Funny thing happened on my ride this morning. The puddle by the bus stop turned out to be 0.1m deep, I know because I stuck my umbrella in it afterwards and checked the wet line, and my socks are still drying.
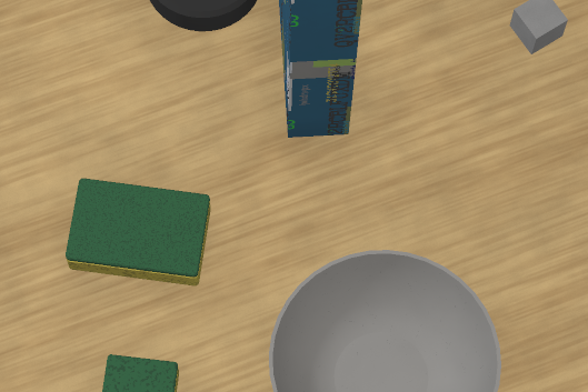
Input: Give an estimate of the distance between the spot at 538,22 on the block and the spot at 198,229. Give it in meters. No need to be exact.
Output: 0.3m
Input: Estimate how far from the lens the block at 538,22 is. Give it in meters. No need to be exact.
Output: 1.7m
